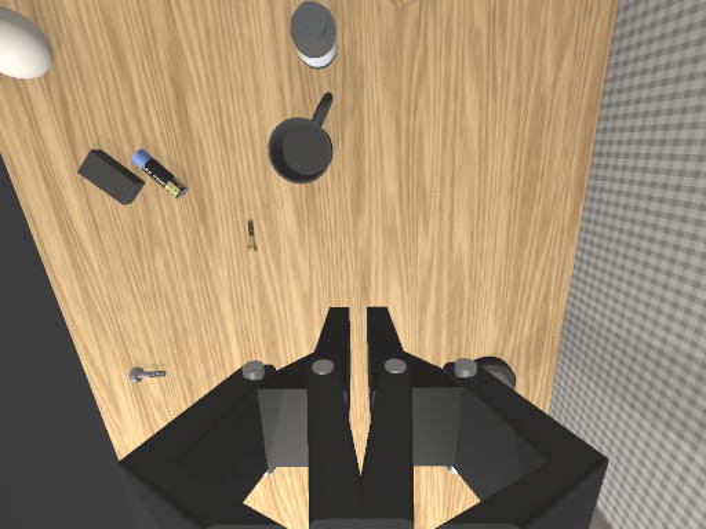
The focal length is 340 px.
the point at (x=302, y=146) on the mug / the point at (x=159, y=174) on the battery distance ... 19 centimetres
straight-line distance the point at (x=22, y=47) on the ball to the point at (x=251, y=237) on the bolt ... 31 centimetres
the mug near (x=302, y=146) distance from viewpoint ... 45 centimetres
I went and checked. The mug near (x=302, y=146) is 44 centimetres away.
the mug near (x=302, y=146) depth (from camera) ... 44 centimetres
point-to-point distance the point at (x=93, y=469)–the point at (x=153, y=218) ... 207 centimetres
